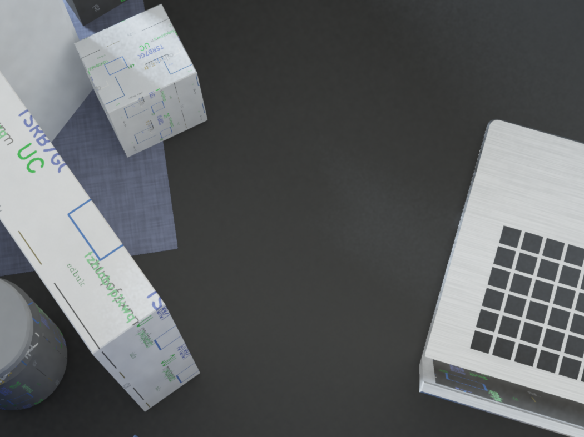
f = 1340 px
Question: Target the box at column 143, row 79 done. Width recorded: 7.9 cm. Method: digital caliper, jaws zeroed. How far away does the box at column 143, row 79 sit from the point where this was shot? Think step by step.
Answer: True size = 7.9 cm (given)
Opposite edges: (99, 100), (189, 58)
Size in pixels = √((189 - 99)² + (100 - 58)²) = 99 px
Distance = focal length × true size / size in pixels = 1340 × 7.9 / 99 = 106.9 cm
